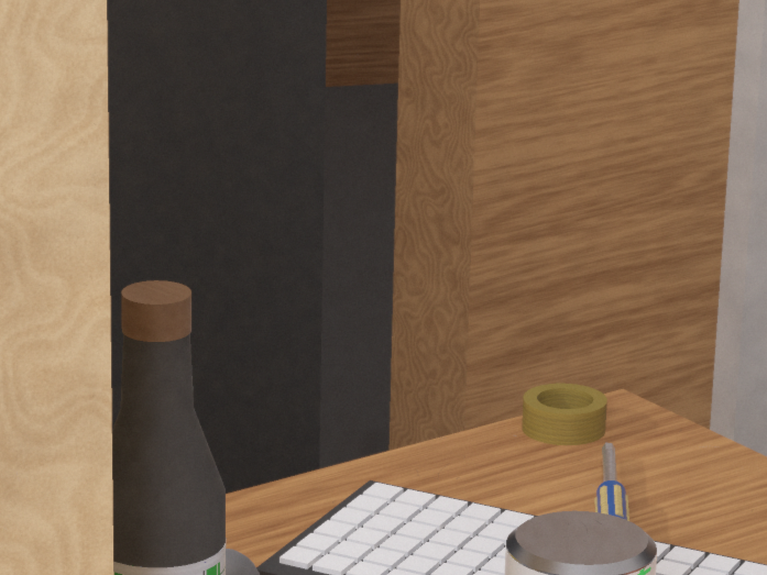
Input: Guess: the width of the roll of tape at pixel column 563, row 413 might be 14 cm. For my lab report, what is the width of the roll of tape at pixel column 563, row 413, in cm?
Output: Around 5 cm.
